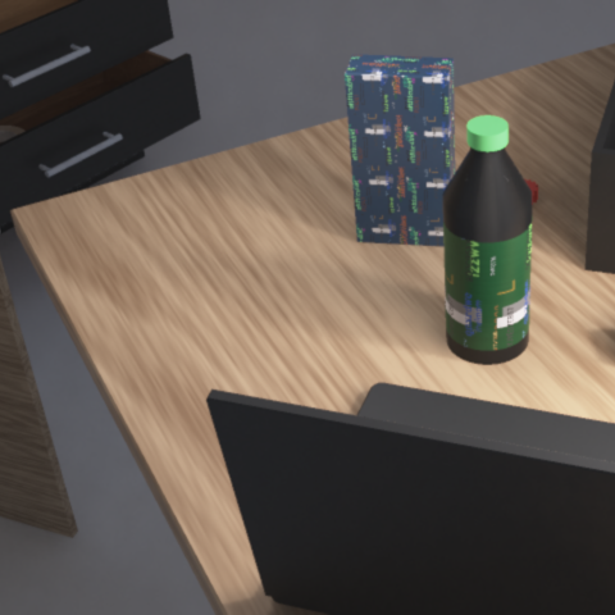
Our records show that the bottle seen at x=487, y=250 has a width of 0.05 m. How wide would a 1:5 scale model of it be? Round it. 0.01 m
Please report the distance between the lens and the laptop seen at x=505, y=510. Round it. 0.52 m
